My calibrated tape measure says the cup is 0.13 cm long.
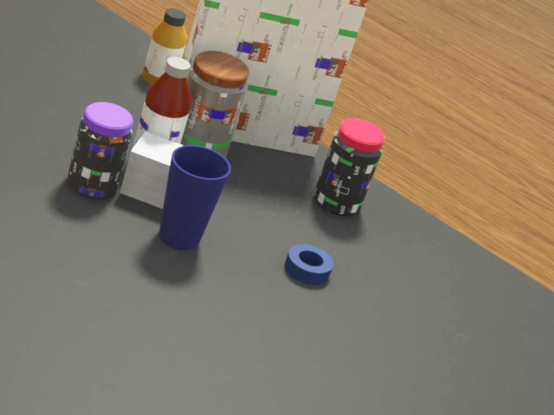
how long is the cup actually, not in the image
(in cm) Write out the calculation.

0.13 cm can't be right, so I'll go by the picture.
Depth: about 168.4 cm
Edge pixels: (186, 250), (203, 146)
Size in the image = sqrt((203 - 186)^2 + (250 - 146)^2) = 105 px
Focal length: about 1390 px
Real size = depth * size in the image / focal length = 168.4 * 105 / 1390 = 12.7 cm
